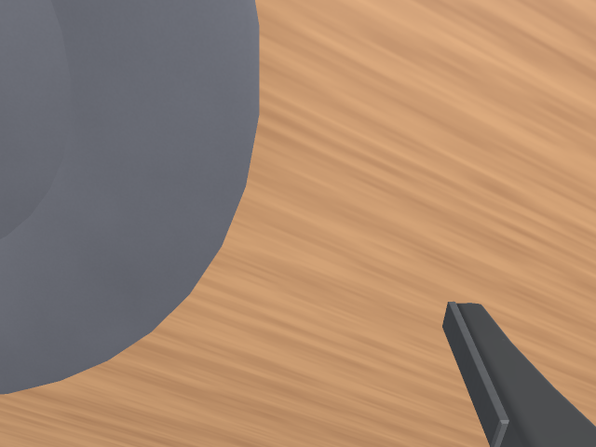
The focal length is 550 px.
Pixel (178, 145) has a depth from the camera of 16.1 centimetres.
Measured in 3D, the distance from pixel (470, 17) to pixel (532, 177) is 5.8 centimetres.
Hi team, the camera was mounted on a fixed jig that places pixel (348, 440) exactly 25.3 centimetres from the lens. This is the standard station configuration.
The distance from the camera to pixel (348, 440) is 25.3 centimetres.
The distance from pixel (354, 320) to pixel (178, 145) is 9.9 centimetres.
